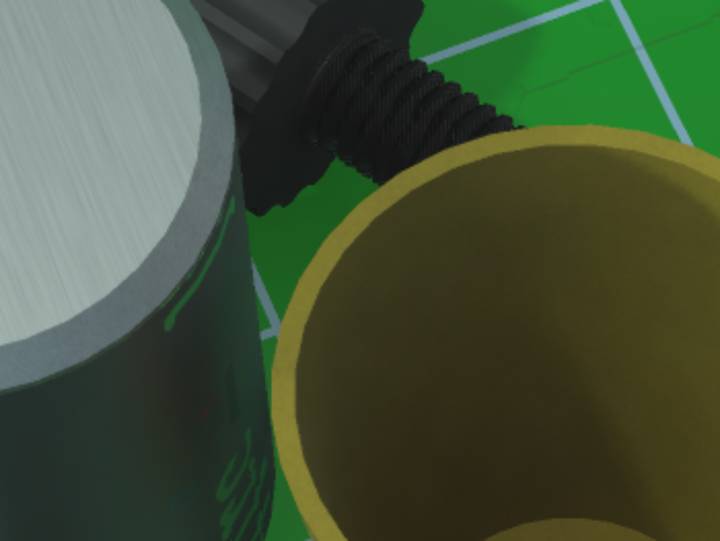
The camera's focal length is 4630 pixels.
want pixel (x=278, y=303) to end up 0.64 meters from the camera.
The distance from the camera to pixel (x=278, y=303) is 0.703 meters.
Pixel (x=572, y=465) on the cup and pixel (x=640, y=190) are 0.069 meters apart.
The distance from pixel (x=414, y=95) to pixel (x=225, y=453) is 0.073 meters.
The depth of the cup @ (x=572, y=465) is 0.668 meters.
